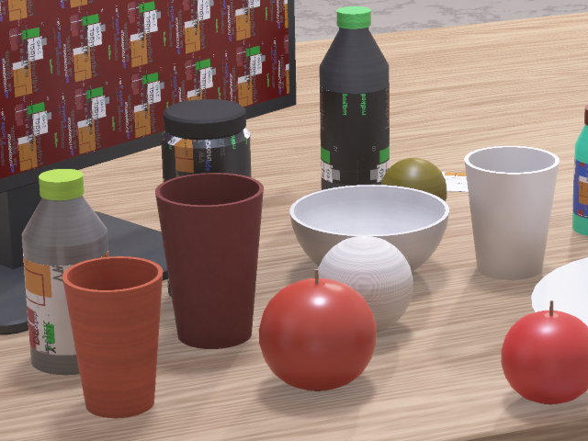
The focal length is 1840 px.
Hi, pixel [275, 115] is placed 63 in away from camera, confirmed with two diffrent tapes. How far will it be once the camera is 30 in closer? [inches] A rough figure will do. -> That comes to 33 in.
